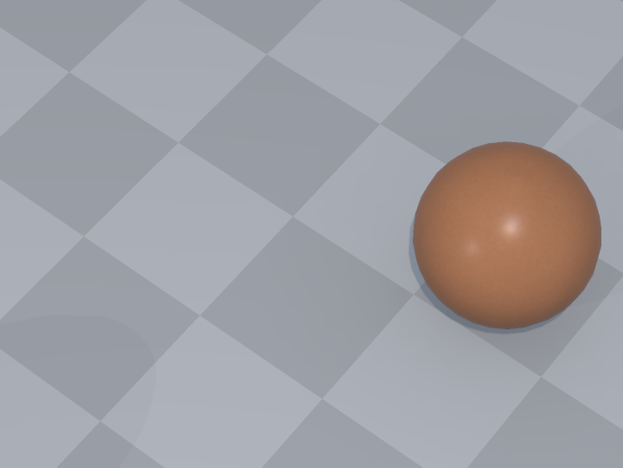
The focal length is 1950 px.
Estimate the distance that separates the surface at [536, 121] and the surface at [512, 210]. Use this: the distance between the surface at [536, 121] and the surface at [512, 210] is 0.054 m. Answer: 0.054 m
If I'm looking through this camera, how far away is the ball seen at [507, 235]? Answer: Approximately 0.322 m
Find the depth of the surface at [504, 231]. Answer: Approximately 0.322 m
